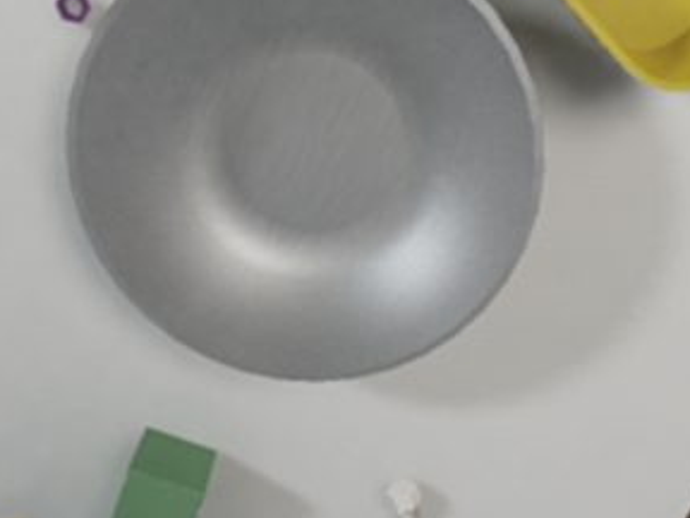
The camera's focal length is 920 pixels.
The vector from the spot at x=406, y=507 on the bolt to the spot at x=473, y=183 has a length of 14.6 cm.
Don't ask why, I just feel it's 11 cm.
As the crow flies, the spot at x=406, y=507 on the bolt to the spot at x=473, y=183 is 14.6 cm.
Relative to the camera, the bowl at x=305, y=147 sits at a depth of 33.3 cm.
